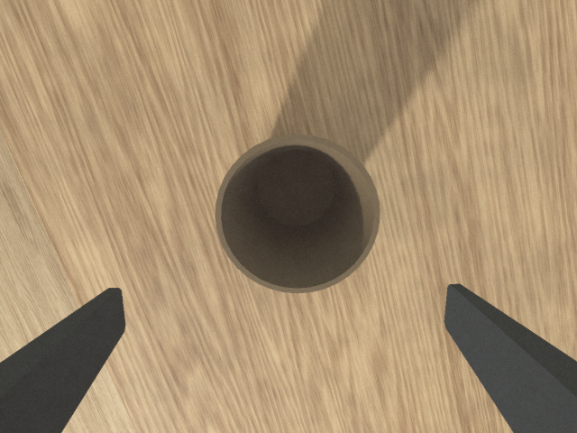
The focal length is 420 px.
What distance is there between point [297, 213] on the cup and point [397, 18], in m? 0.139m.
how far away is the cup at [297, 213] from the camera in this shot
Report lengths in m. 0.29m.
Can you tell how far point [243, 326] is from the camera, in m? 0.318m.
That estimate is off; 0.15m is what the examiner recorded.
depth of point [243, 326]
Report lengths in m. 0.15m.
